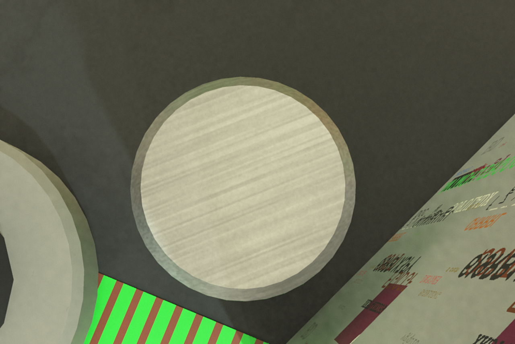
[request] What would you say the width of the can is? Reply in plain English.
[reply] 7.3 cm
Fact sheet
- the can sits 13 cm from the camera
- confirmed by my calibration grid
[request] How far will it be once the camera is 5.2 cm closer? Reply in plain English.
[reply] It works out to 7.8 cm.
